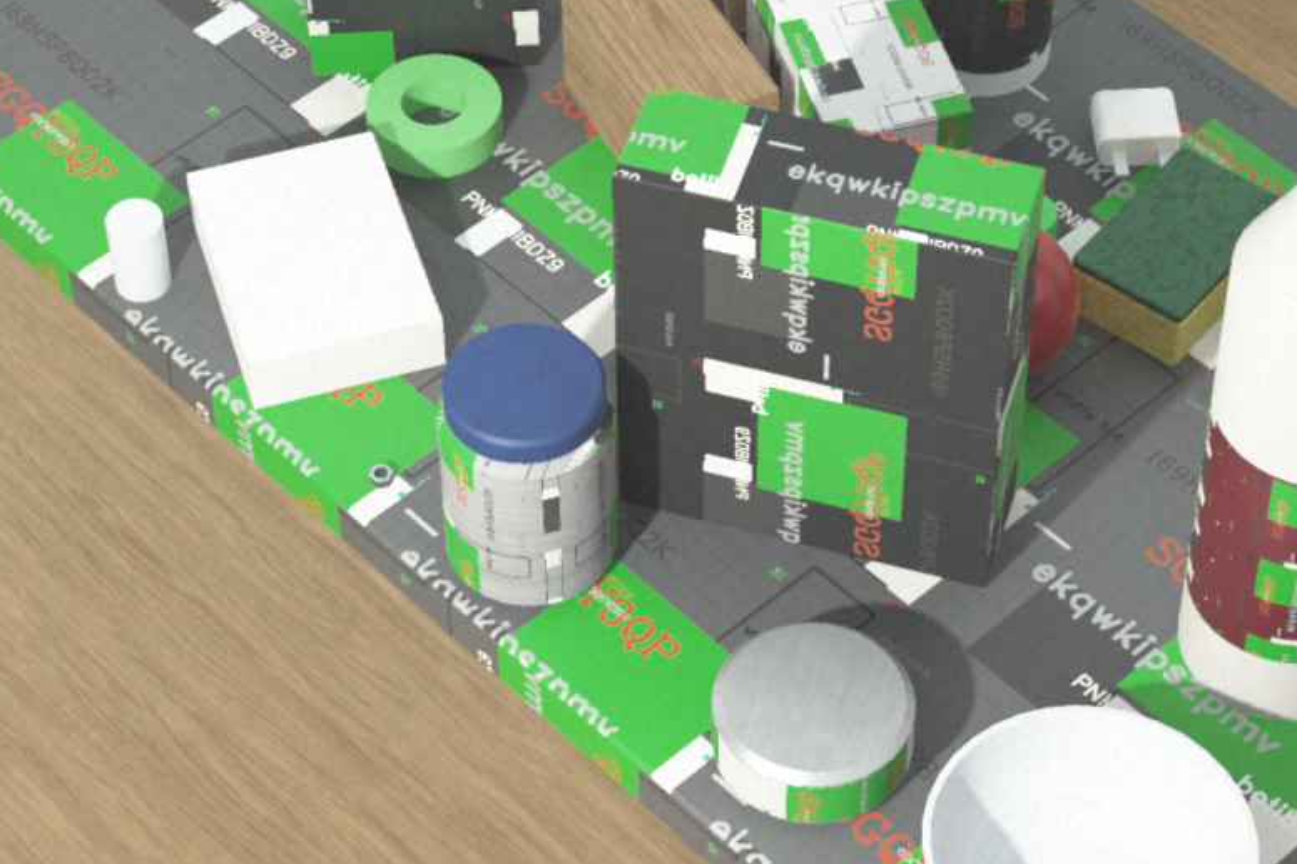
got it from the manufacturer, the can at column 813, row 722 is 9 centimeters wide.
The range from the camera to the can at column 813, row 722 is 177 centimeters.
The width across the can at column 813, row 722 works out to 9 centimeters.
